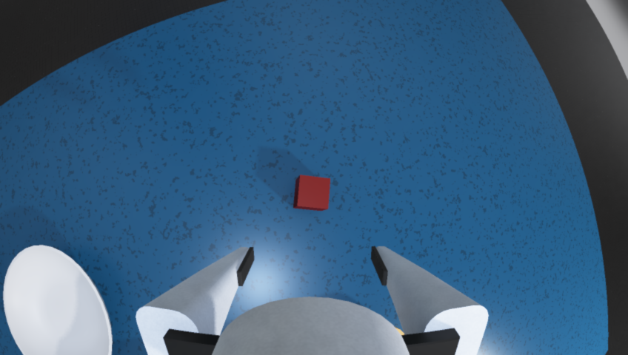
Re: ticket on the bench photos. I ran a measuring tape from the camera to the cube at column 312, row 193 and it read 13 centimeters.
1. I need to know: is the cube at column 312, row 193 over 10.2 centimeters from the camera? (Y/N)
Y
